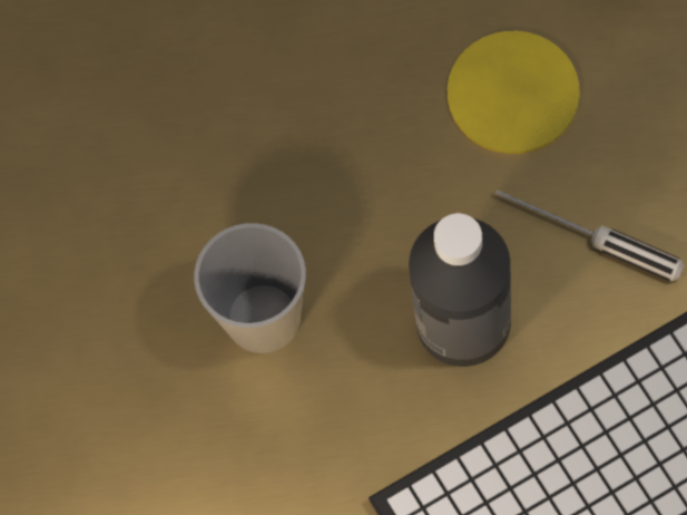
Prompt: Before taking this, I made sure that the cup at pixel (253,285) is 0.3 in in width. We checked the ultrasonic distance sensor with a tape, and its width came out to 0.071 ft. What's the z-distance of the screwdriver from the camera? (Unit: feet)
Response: Close to 5.3 ft.

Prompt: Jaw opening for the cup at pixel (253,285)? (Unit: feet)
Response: I think there's been a mix-up: it looks like 0.3 ft, not 0.3 in.

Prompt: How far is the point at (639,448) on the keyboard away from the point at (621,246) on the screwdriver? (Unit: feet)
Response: My estimate is 0.5 ft.

